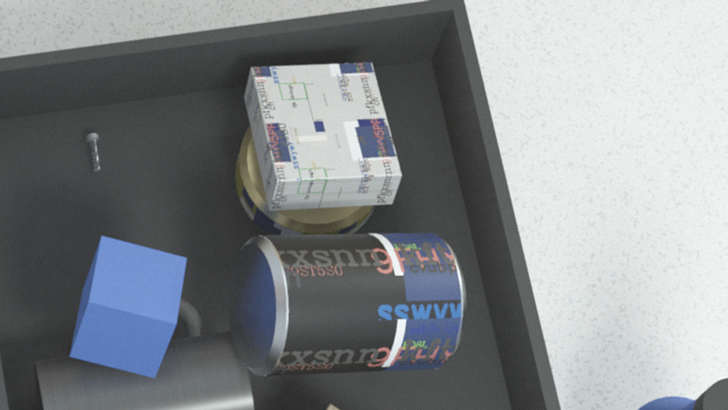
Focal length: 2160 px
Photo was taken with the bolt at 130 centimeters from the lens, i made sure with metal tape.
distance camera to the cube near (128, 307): 115.6 centimeters.
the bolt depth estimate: 130 centimeters.
